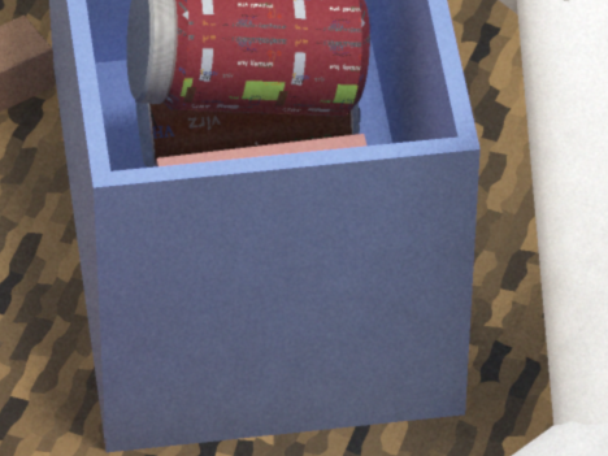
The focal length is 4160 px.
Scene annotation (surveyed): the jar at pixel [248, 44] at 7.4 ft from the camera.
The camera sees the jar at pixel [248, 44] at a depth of 7.4 ft.
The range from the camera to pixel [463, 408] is 7.6 ft.
